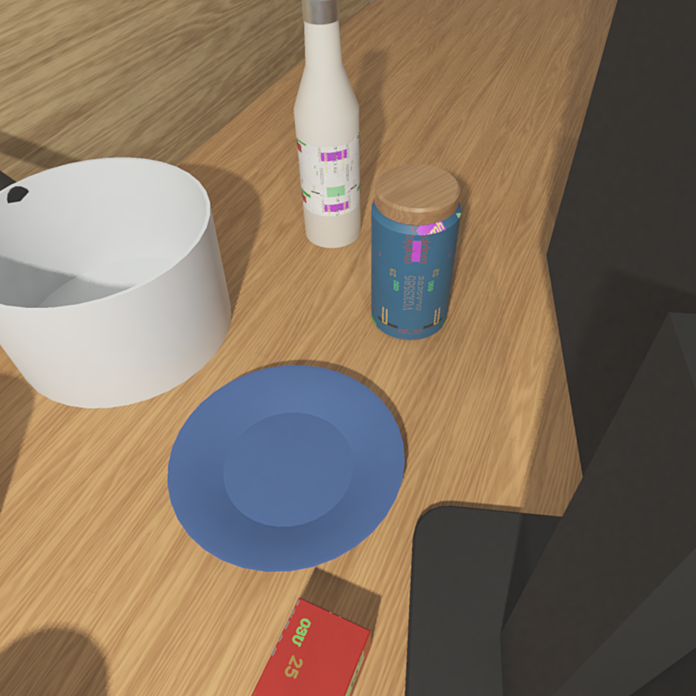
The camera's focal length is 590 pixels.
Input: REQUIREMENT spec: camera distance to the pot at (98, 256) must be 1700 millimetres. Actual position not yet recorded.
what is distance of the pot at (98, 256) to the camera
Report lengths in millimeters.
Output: 597 millimetres
